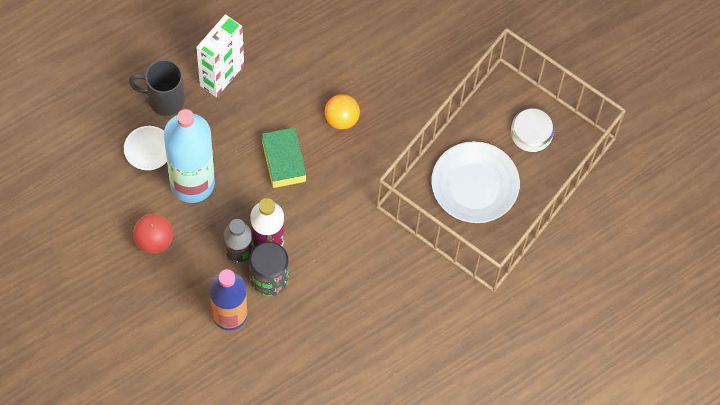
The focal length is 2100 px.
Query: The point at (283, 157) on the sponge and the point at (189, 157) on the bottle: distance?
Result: About 0.27 metres.
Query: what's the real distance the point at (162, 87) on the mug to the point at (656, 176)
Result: About 1 metre.
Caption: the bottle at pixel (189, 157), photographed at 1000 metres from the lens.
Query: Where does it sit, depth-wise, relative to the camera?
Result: I think there's been a mix-up: it looks like 3.92 metres, not 1000 metres.
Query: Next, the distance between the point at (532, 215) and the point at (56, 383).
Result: About 0.98 metres.
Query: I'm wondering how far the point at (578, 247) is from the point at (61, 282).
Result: About 1.01 metres.
